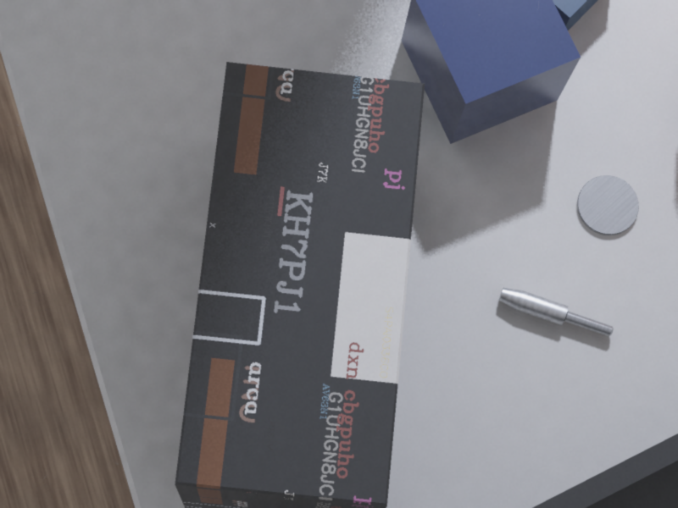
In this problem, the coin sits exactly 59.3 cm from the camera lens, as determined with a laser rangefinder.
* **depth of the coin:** 59.3 cm
